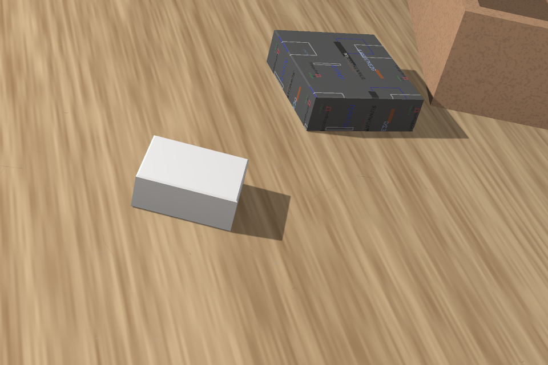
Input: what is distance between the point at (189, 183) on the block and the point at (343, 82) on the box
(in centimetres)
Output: 16
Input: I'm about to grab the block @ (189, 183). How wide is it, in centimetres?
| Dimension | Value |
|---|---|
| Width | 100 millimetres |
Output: 10
